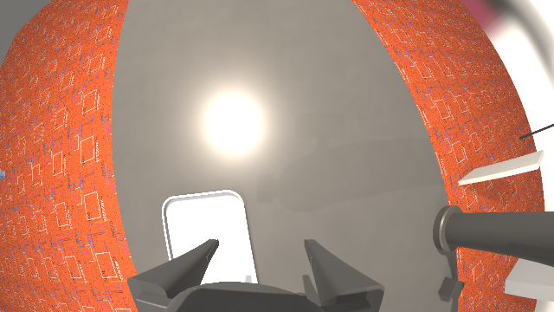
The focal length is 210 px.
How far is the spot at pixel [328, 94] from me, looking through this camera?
About 0.318 meters.
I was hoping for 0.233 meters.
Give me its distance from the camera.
About 0.318 meters.
